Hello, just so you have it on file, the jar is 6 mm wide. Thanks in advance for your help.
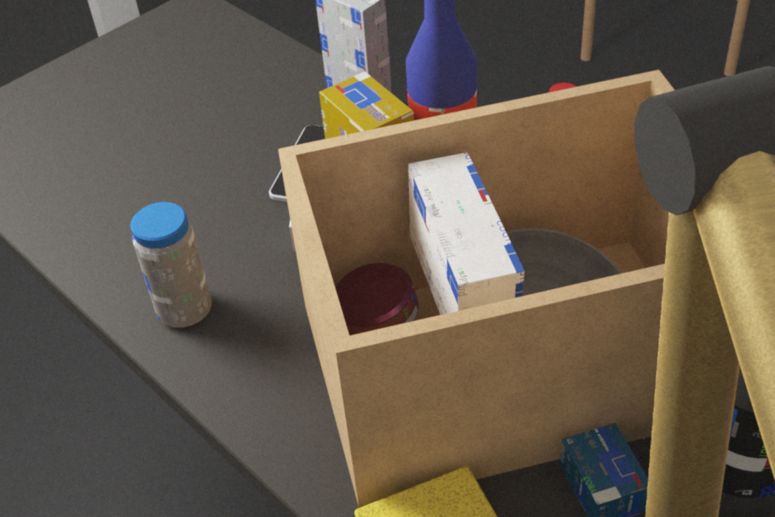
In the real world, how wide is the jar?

Roughly 6cm. The 6 mm figure must have the wrong number or unit.

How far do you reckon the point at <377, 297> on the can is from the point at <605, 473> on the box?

My estimate is 27.5cm.

